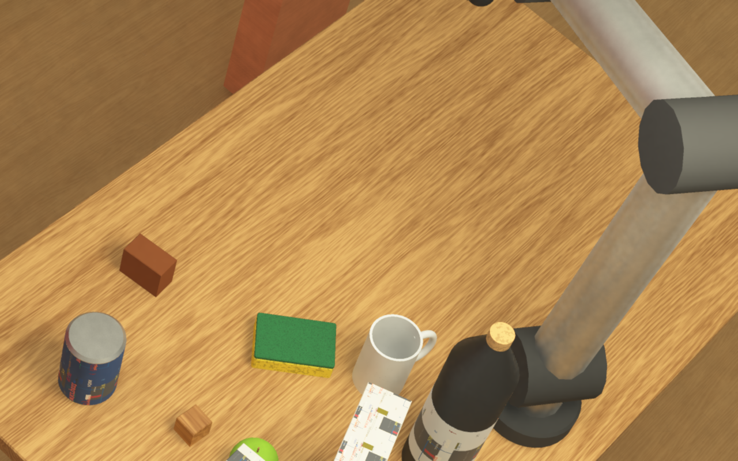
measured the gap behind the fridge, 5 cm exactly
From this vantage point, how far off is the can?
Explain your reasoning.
True size ≈ 7.3 cm
Edge pixels: (62, 352), (121, 364)
Apparent size = √((121 - 62)² + (364 - 352)²) = 60 px
Focal length ≈ 1810 px
Distance from the camera = focal length · true size / apparent size = 1810 · 7.3 / 60 = 220.2 cm
